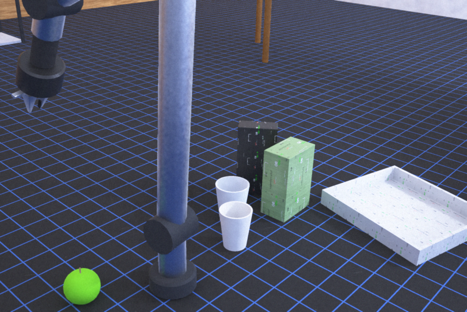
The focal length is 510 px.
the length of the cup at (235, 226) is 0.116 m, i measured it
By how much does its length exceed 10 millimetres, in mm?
106
